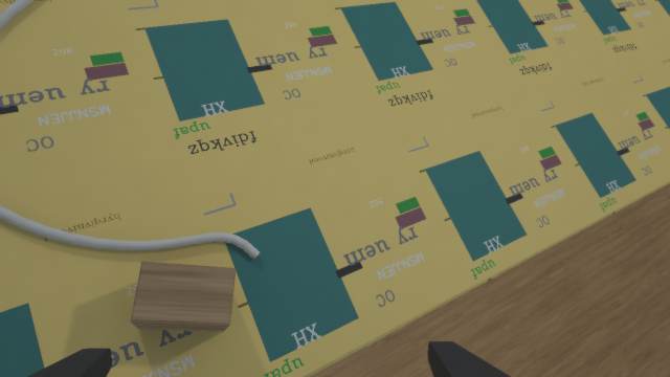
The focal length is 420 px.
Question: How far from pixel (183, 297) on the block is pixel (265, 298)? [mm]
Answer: about 61 mm

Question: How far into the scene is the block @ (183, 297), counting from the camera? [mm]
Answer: about 191 mm

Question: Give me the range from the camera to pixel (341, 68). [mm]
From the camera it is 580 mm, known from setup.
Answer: 580 mm

